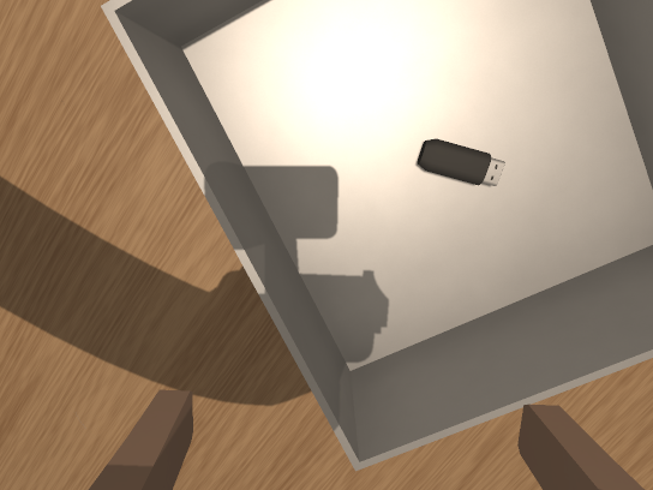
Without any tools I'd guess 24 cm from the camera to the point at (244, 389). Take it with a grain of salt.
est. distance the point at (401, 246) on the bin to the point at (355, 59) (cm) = 12
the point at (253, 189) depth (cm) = 28
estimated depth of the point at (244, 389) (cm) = 32
